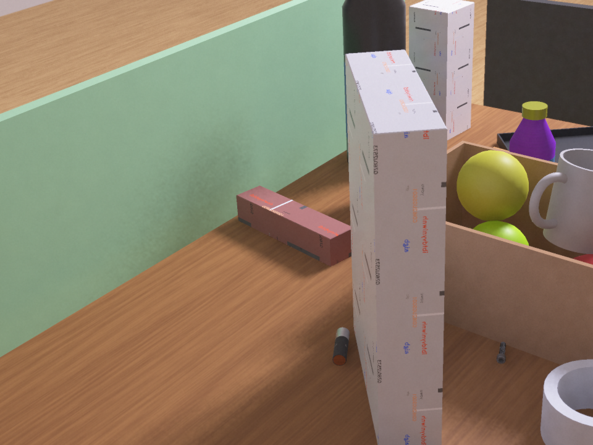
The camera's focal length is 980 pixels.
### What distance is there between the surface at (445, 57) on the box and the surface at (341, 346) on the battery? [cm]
~60 centimeters

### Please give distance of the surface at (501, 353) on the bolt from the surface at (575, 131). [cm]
Looks like 60.7 centimeters.

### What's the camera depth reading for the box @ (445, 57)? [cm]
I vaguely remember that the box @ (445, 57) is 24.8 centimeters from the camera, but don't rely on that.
Close to 144.5 centimeters.

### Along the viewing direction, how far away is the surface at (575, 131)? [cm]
148.7 centimeters.

